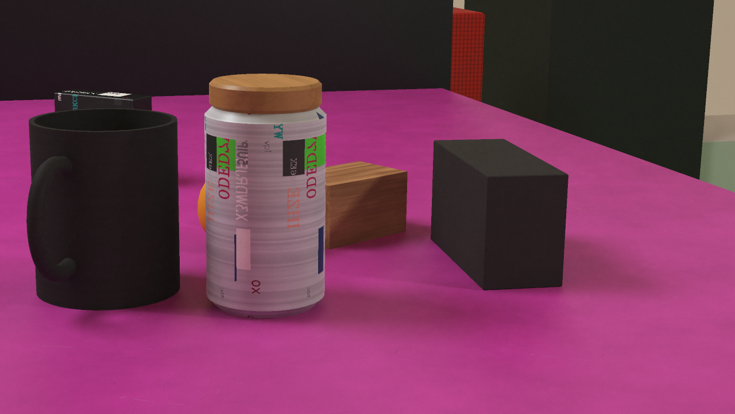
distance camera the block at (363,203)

~35.1 in

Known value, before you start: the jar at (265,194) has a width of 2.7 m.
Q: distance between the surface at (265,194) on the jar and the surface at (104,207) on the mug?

~3.8 in

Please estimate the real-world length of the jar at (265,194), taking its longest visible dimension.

~5.7 in

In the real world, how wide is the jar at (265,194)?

About 2.7 in, going by the photo. Is 2.7 m a typo?

